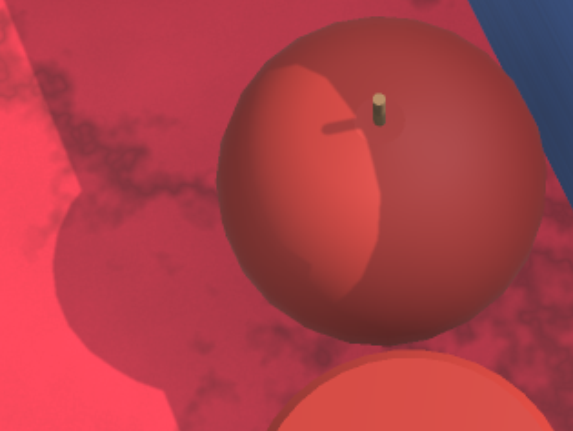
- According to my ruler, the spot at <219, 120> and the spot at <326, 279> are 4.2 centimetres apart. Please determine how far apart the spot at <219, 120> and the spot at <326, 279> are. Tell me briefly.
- From the spot at <219, 120> to the spot at <326, 279> it is 4.2 centimetres.
